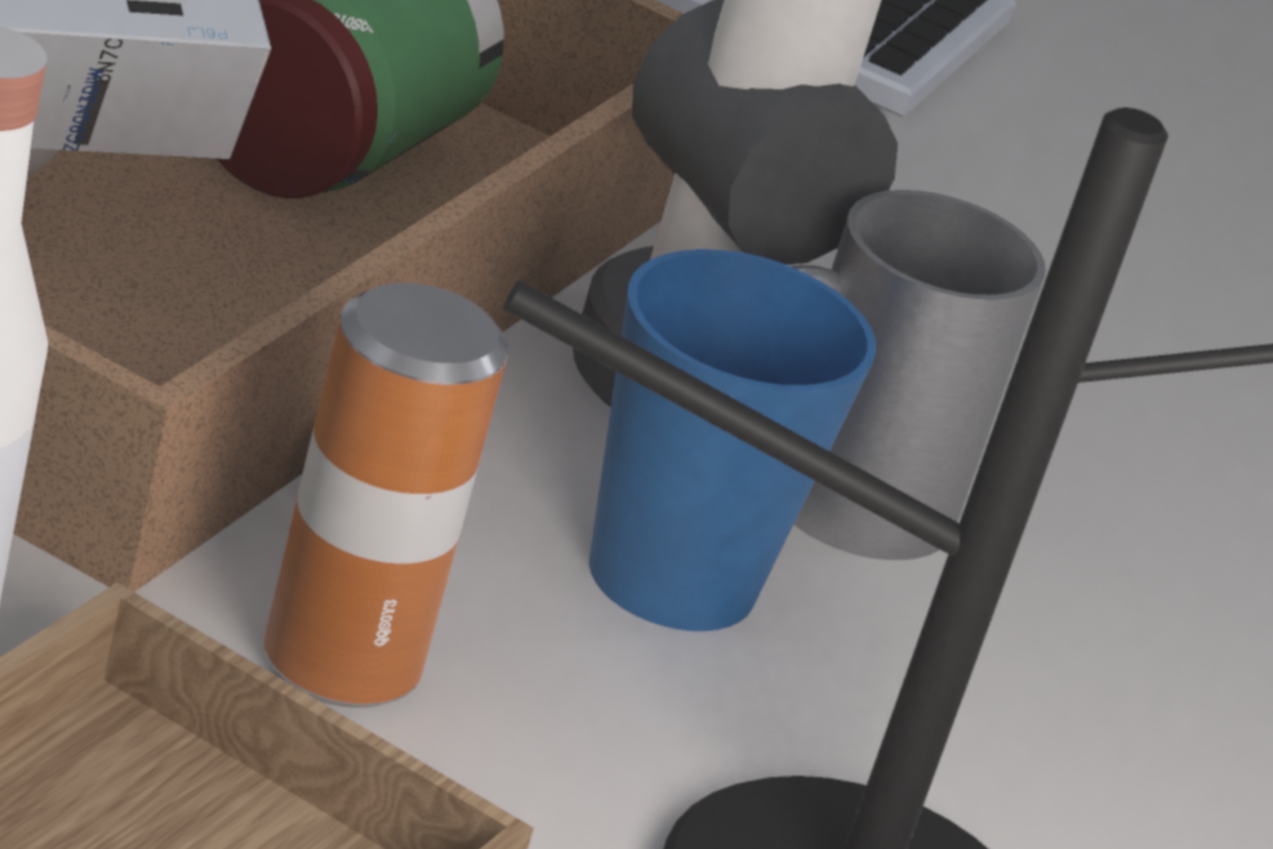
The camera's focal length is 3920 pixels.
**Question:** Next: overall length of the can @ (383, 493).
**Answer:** 0.14 m

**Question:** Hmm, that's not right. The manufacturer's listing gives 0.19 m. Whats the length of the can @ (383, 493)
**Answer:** 0.19 m

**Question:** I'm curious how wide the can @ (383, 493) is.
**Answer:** 0.07 m

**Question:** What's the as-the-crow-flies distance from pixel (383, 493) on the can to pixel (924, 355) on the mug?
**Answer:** 0.32 m

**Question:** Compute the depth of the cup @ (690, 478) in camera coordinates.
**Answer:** 1.76 m

